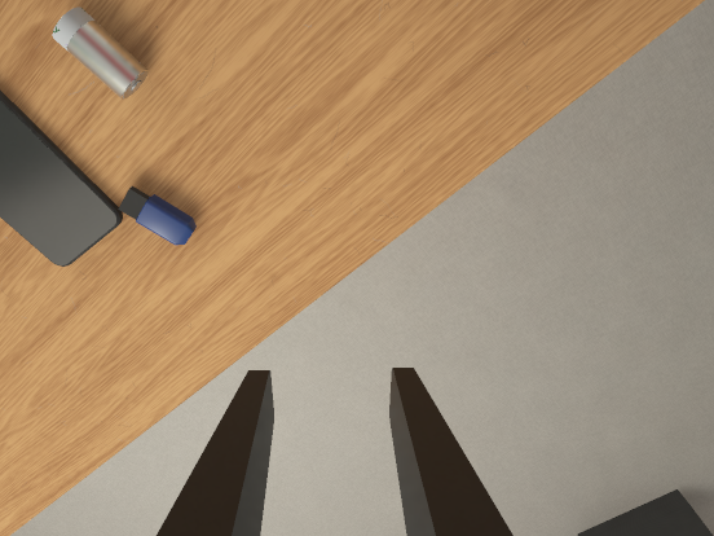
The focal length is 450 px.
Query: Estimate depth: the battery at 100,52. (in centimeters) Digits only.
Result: 27
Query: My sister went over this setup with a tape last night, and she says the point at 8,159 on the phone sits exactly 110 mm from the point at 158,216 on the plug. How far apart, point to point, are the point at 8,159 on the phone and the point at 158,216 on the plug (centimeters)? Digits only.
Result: 11
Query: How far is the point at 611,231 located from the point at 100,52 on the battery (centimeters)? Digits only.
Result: 123.6
